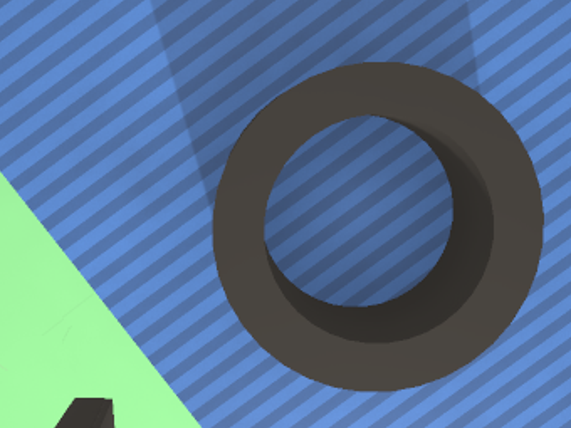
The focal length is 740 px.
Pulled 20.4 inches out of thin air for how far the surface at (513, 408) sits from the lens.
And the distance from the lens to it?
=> 12 inches
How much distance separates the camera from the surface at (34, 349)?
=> 11.5 inches
